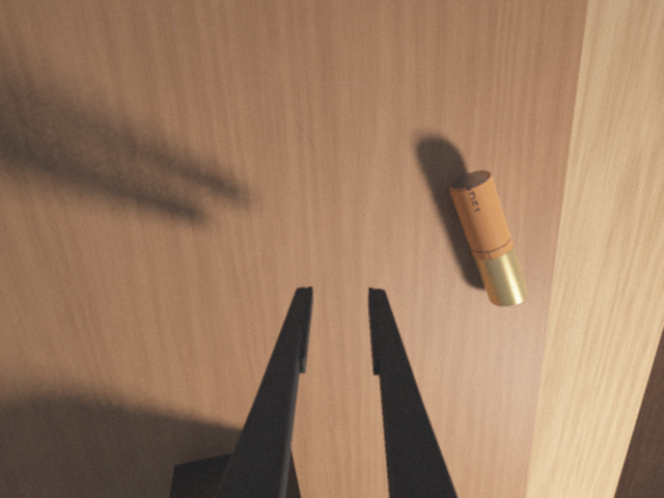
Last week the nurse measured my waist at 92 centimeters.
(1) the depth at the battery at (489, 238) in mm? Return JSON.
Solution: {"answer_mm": 175}
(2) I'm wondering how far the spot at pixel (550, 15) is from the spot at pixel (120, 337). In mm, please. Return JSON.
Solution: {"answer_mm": 229}
